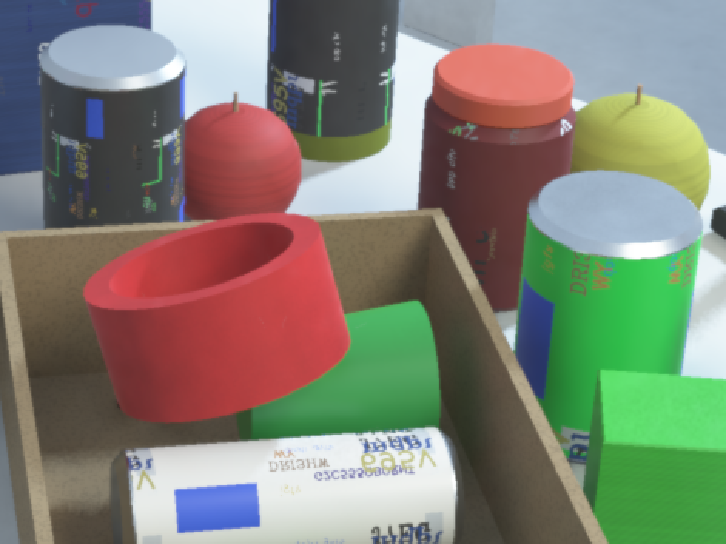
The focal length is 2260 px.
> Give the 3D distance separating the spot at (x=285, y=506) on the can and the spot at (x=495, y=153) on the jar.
approximately 24.4 centimetres
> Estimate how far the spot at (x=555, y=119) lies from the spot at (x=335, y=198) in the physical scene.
approximately 17.7 centimetres
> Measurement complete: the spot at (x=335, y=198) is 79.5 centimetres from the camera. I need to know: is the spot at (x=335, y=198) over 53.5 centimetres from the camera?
yes
